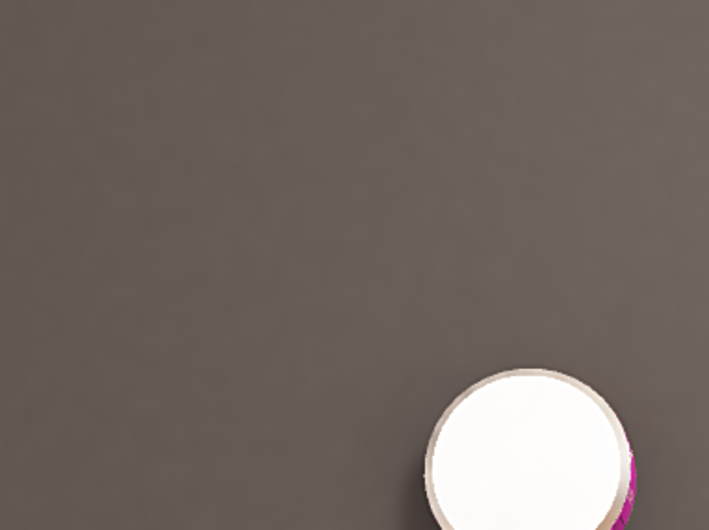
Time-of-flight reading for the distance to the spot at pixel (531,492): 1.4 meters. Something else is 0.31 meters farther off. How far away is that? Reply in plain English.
That would be 1.71 meters.
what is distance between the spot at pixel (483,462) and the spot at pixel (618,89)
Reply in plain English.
I get 0.21 meters.
